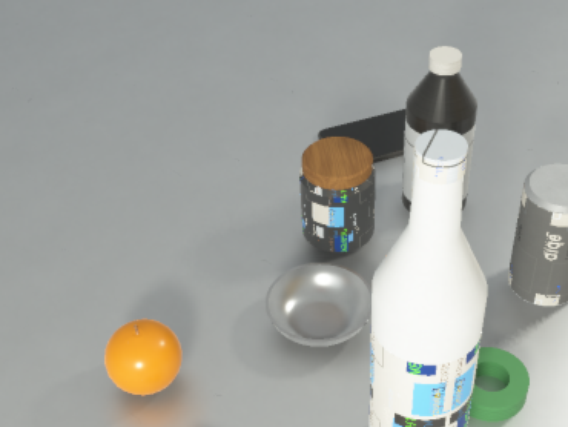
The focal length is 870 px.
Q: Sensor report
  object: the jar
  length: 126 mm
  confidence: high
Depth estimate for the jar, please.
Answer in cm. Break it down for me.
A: Physical span = 12.6 cm (your figure)
Opposite edges: (337, 137), (337, 252)
Span in pixels = 252 − 137 = 115 px
Distance = focal length × physical span ÷ span in pixels = 870 × 12.6 ÷ 115 = 95.3 cm
